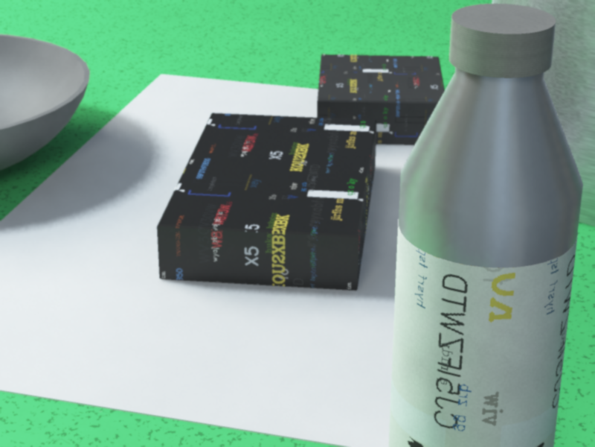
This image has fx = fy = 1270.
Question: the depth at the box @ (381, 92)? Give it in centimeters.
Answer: 71.3 cm

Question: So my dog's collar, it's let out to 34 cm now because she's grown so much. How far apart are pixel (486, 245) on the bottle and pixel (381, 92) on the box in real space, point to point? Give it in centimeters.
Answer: 35.3 cm

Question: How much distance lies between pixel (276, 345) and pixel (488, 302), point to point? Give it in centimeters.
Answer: 15.9 cm

